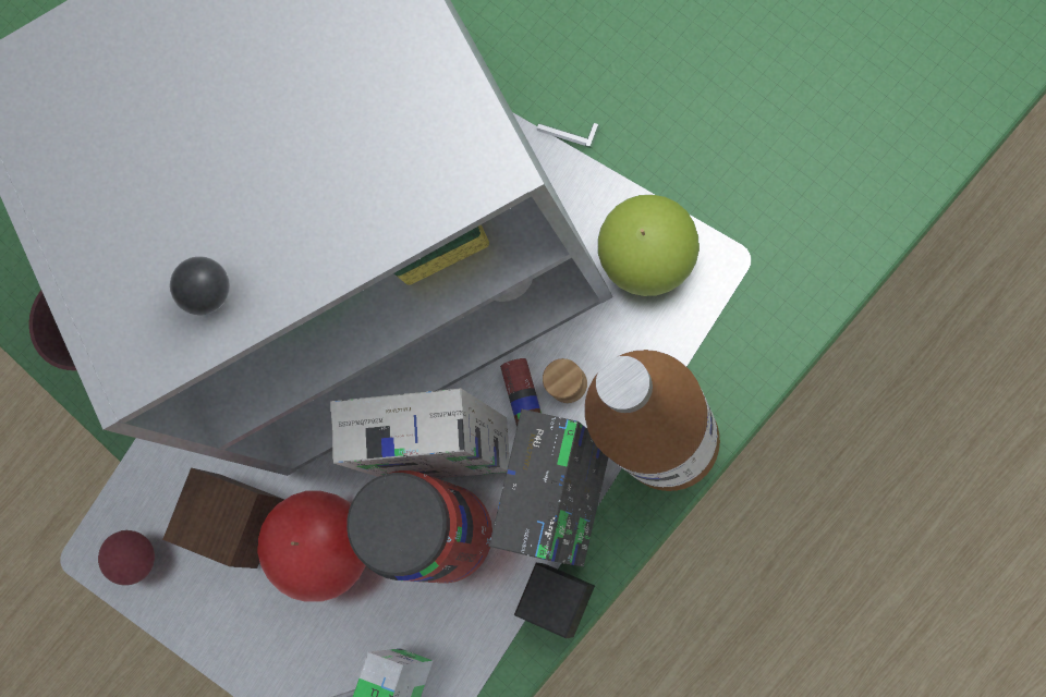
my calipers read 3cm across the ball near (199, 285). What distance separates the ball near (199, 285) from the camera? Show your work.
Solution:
Physical span = 3.0 cm (your figure)
Edges: (170, 285), (229, 285)
Span in the image = 229 - 170 = 59 px
Focal length ~ 1480 px
Depth = focal length * physical span / span in the image = 1480 * 3.0 / 59 = 75.3 cm
